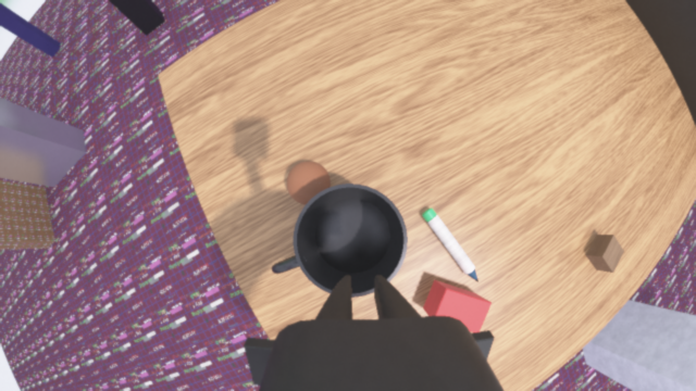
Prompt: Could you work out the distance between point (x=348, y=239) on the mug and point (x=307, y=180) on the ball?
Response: Roughly 0.085 meters

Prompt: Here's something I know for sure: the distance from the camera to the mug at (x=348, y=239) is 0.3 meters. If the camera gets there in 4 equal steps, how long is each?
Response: 0.075 meters

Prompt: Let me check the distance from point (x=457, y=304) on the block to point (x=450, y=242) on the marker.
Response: Roughly 0.066 meters

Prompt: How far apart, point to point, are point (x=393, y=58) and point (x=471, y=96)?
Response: Roughly 0.105 meters

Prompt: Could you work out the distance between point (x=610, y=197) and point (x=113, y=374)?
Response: Roughly 2.256 meters

